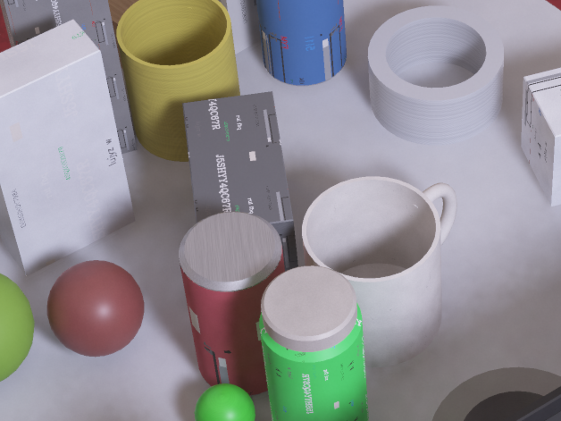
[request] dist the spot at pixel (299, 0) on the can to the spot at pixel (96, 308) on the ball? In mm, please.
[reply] ~291 millimeters.
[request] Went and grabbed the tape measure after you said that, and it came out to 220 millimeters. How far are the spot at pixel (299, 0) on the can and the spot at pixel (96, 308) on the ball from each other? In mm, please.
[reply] 220 millimeters.
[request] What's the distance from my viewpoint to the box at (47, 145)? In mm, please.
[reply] ~950 millimeters.
